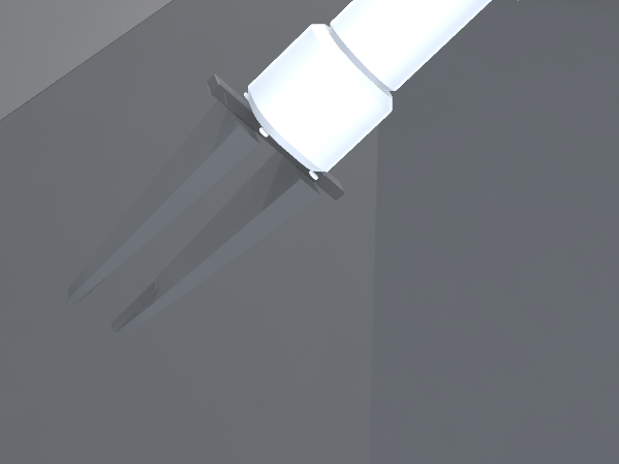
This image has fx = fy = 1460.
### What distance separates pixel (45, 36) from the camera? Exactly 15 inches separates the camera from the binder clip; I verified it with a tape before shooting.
~72.1 inches

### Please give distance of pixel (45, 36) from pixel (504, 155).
~35.8 inches

